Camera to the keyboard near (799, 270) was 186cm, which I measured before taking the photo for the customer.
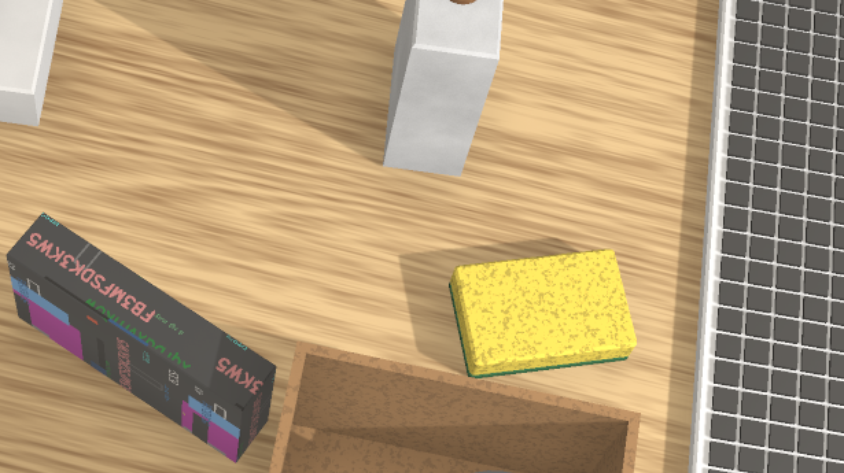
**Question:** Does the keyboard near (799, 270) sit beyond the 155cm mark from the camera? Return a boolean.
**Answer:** true

